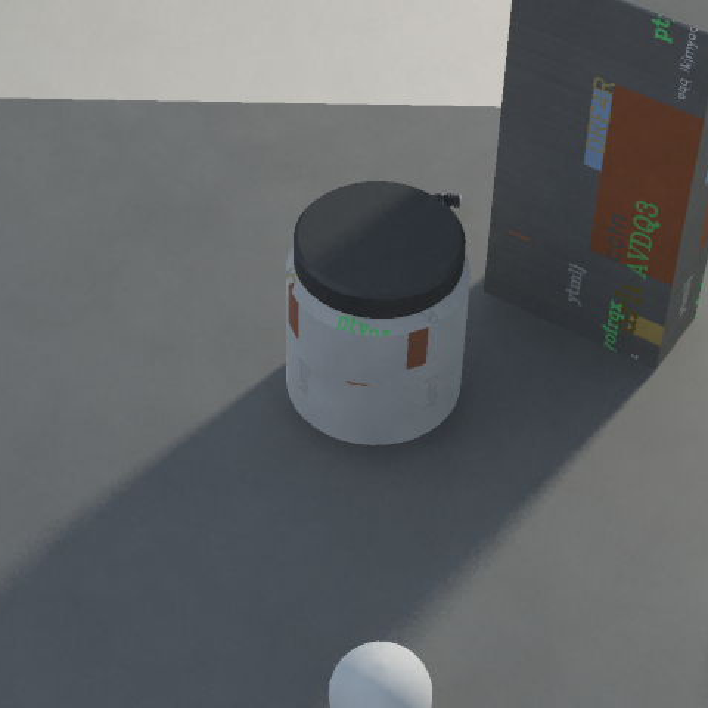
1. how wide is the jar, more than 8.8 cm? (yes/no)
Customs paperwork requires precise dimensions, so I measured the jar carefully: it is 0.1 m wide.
Yes
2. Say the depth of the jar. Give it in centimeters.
107.5
